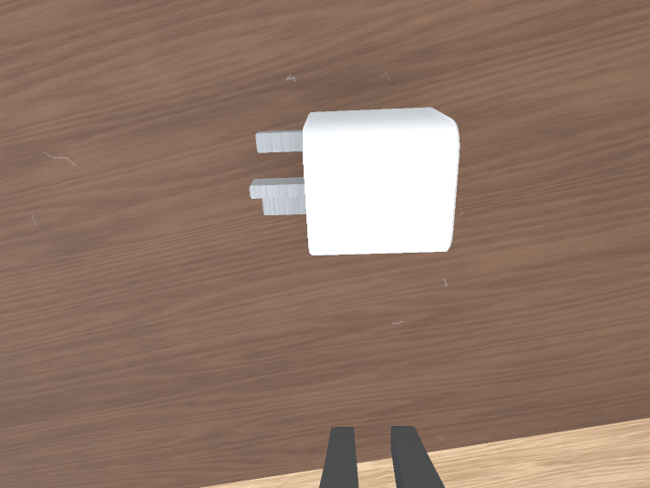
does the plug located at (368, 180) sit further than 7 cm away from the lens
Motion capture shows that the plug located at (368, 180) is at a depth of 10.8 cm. yes
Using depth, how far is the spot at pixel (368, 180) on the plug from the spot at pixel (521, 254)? 8.2 cm
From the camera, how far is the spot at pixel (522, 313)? 16.9 cm
